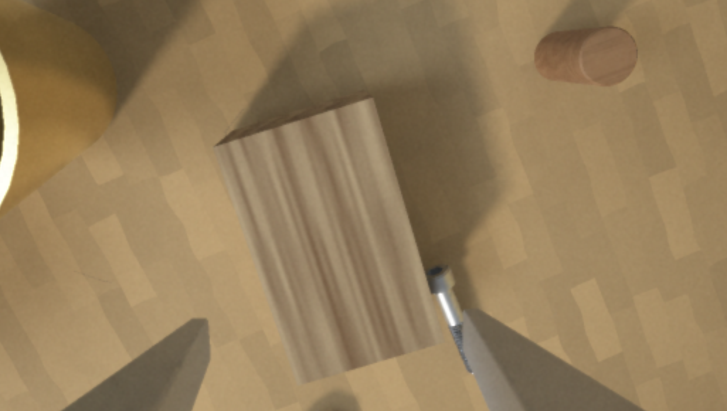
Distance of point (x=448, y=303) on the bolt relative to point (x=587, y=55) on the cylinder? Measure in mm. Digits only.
109
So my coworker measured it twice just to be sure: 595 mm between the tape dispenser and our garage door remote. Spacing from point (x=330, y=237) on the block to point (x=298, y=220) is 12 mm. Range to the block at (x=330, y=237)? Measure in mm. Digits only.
183
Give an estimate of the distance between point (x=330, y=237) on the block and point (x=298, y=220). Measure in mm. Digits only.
12
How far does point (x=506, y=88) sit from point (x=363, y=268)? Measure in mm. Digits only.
89
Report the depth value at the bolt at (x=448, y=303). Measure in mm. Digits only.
225
